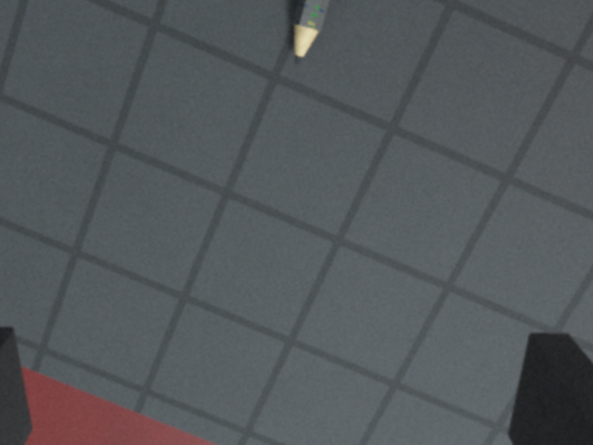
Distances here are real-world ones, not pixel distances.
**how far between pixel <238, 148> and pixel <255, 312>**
About 2.3 in.

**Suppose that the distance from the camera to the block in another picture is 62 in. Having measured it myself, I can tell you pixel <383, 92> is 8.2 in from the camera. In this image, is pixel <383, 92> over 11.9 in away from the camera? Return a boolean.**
False

